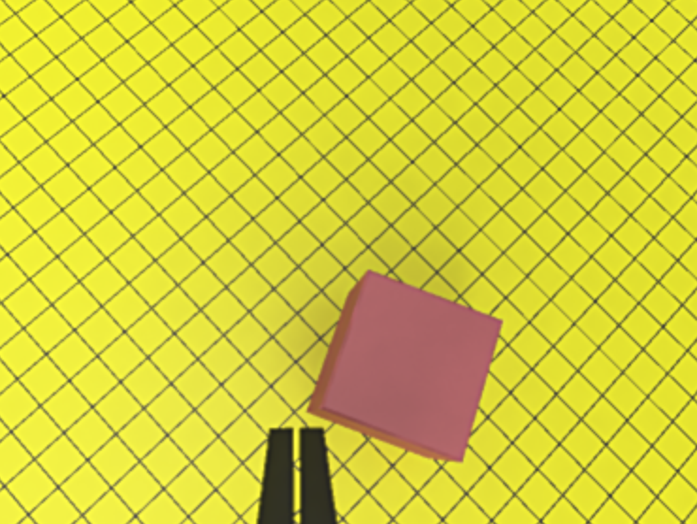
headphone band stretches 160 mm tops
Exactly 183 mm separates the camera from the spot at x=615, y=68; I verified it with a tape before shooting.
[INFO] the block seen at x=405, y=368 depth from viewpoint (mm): 134
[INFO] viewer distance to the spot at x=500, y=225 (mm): 170
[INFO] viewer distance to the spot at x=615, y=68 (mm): 183
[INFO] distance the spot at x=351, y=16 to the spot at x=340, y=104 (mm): 23
